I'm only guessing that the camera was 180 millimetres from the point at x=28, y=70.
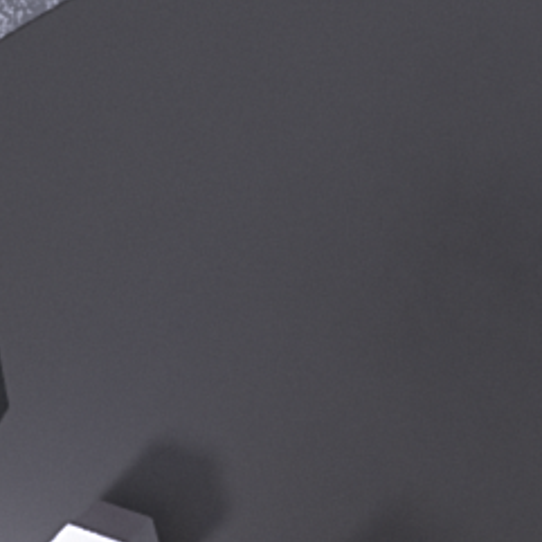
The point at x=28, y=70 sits 311 millimetres from the camera.
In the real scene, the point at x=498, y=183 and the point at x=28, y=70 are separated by 185 millimetres, point to point.
